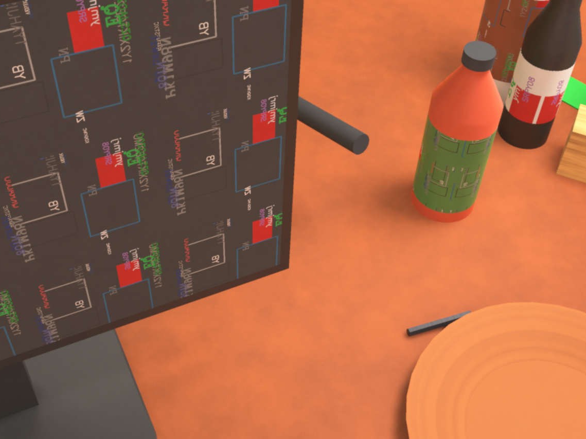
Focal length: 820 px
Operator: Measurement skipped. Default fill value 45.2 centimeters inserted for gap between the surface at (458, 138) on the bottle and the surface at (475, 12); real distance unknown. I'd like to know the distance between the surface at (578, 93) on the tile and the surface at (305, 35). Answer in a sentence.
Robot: From the surface at (578, 93) on the tile to the surface at (305, 35) it is 36.1 centimeters.
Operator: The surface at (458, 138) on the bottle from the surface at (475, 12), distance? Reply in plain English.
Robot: Straight-line distance, the surface at (458, 138) on the bottle to the surface at (475, 12): 42.6 centimeters.
